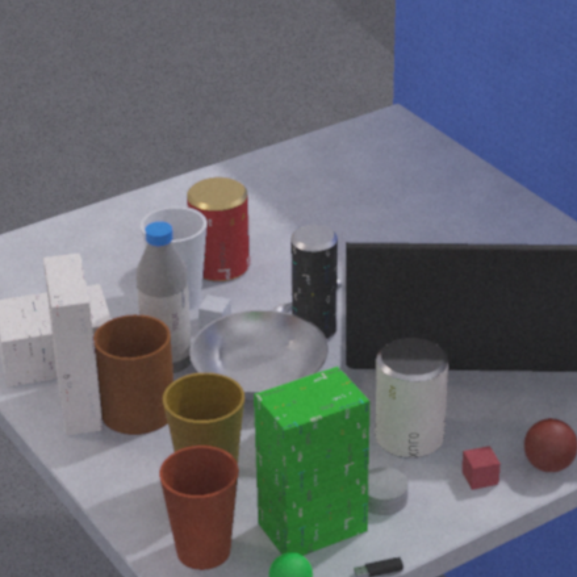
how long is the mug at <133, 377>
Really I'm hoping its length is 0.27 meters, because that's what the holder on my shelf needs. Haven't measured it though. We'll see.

Estimated 0.13 meters.

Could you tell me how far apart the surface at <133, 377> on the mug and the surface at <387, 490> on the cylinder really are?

approx 0.29 meters

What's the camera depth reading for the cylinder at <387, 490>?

Estimated at 1.71 meters.

